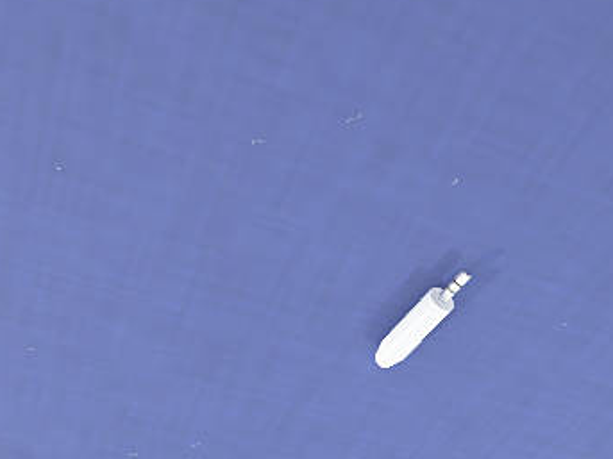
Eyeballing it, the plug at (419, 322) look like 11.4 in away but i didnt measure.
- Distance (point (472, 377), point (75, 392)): 5.8 in
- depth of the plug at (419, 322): 9.3 in
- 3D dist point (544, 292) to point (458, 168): 2.3 in
